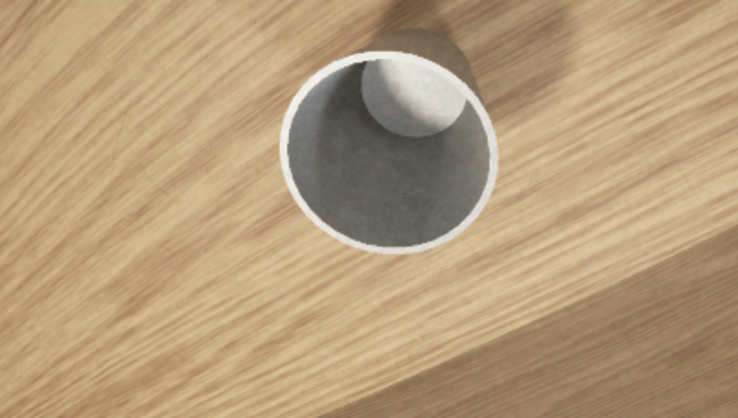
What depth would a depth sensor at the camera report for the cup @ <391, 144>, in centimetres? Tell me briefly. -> The cup @ <391, 144> is at a depth of 35.2 cm.
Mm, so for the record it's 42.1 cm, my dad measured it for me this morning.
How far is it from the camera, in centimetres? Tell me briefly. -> The camera is separated from the cup @ <391, 144> by 42.1 cm.
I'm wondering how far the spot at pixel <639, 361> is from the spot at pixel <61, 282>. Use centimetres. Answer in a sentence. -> The Euclidean distance from the spot at pixel <61, 282> to the spot at pixel <639, 361> measures 143.5 cm.
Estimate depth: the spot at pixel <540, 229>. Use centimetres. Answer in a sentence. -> The scene depth at the spot at pixel <540, 229> is 45.1 cm.
